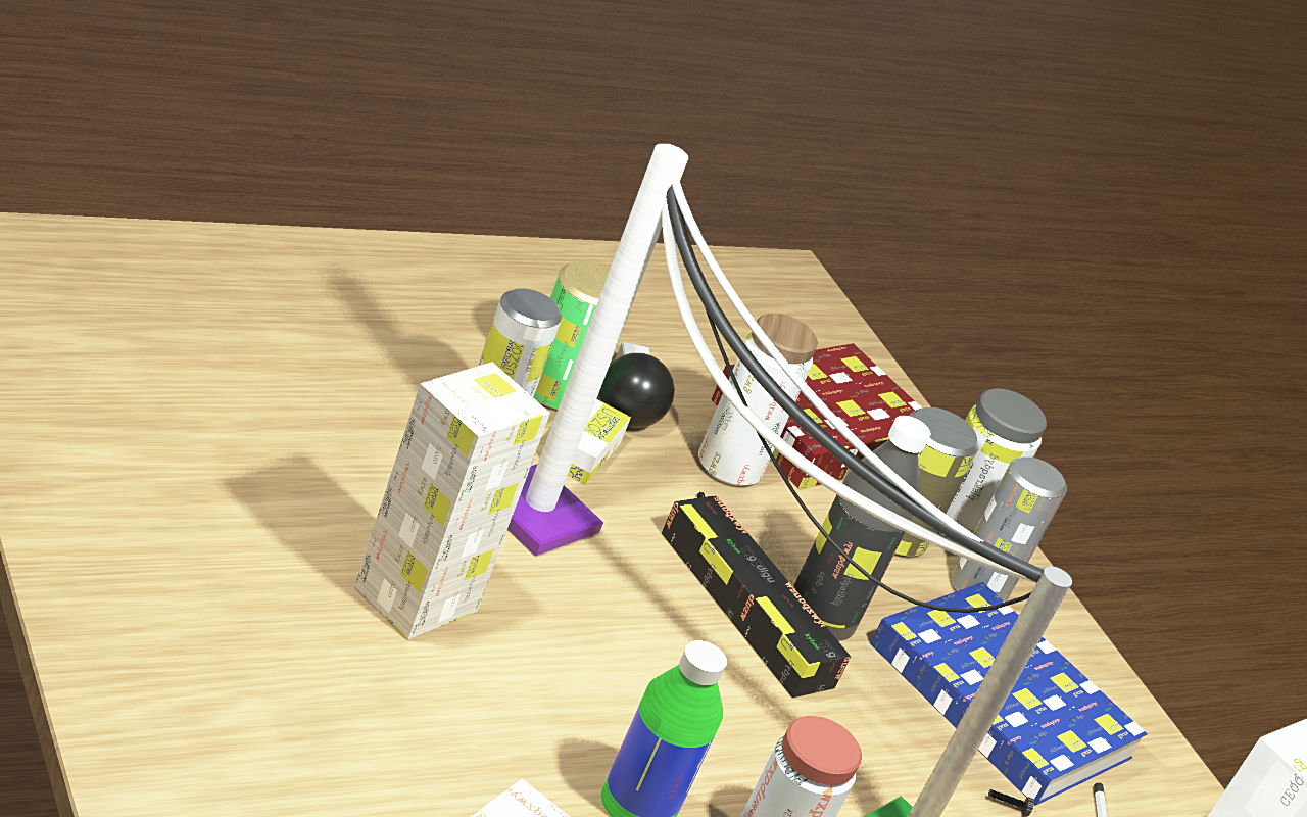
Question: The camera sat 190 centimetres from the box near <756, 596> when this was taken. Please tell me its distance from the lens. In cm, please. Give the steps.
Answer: Distance = 190.0 cm (from the question)
No estimate is needed, so the answer is 190.0 cm.
